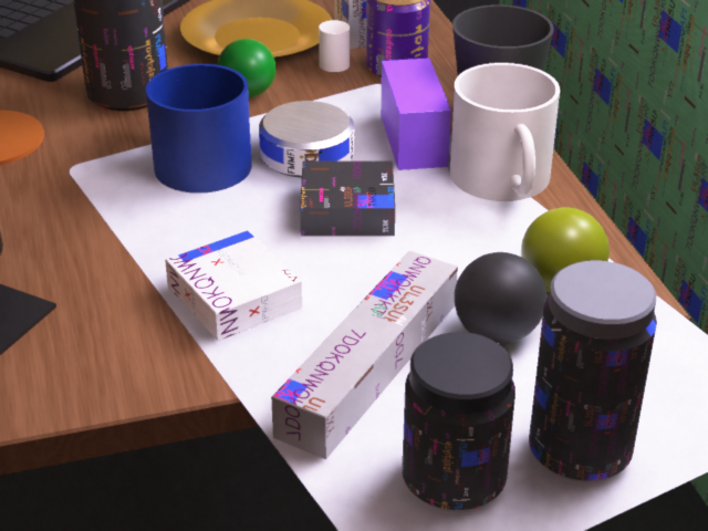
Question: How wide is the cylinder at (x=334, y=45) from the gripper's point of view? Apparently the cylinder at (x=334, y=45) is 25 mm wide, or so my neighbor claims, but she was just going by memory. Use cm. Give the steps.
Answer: Distance from the camera ≈ 125.8 cm
Edges: (319, 46), (349, 46)
Span in pixels = 349 − 319 = 30 px
Focal length ≈ 1260 px
Physical span = distance from the camera × span in pixels / focal length = 125.8 × 30 / 1260 = 3.0 cm
